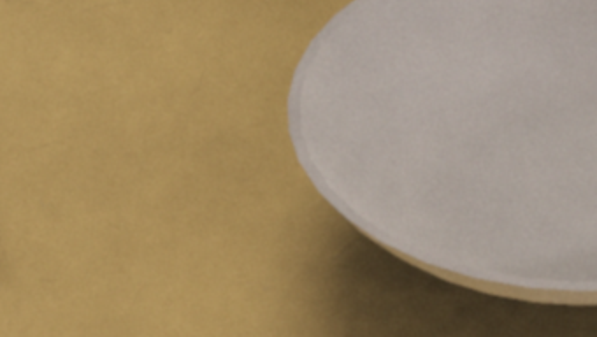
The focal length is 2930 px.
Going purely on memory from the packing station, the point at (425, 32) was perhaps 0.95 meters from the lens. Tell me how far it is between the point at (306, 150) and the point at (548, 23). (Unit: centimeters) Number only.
9.6
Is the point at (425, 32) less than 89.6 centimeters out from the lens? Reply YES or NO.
YES
